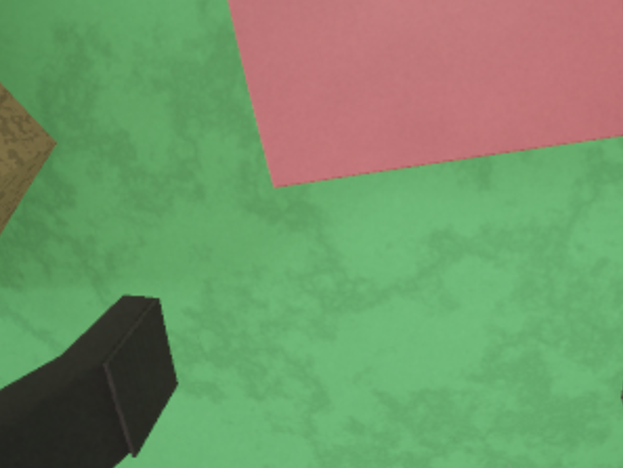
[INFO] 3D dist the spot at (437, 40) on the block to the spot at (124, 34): 9 cm
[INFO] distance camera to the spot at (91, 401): 10 cm
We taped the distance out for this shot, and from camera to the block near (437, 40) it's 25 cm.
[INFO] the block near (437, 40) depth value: 25 cm
